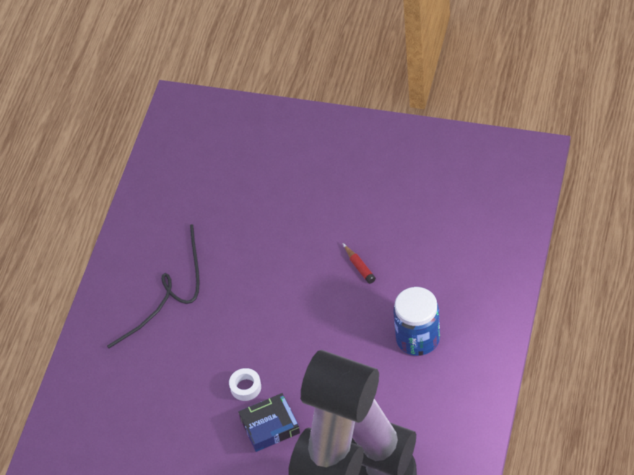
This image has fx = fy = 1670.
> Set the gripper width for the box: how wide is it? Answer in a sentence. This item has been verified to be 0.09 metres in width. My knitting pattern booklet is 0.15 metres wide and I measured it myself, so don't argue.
That's given as 0.09 metres.
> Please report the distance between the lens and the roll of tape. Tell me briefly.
Depth: 3.12 metres.
